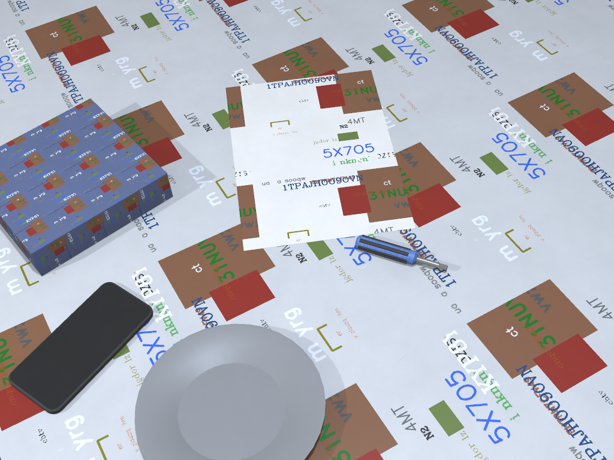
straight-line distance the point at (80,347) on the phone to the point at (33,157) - 10.9 inches
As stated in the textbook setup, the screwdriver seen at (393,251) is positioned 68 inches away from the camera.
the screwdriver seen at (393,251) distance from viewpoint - 68 inches
